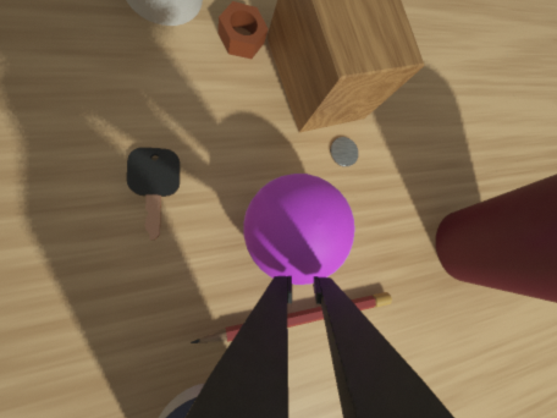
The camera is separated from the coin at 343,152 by 7.8 inches.
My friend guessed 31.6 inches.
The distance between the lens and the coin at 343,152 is 7.8 inches.
